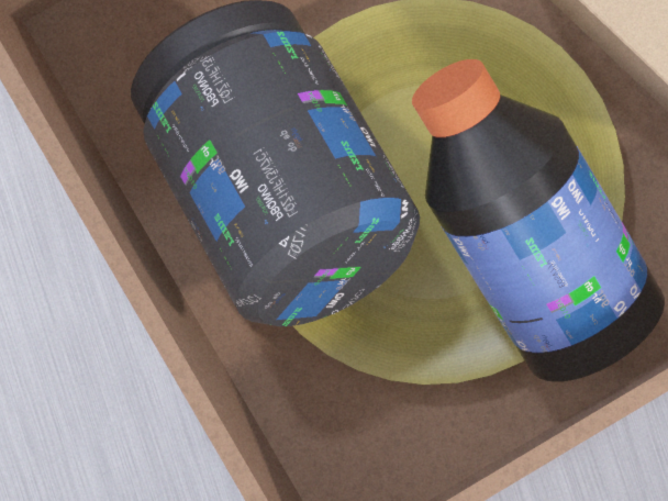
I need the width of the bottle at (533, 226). Roughly 5.8 cm.
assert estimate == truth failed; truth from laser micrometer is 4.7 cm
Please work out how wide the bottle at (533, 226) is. I'll go with the given 4.7 cm.
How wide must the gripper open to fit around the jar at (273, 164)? 6.1 cm
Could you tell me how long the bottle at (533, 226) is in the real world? 10.5 cm.
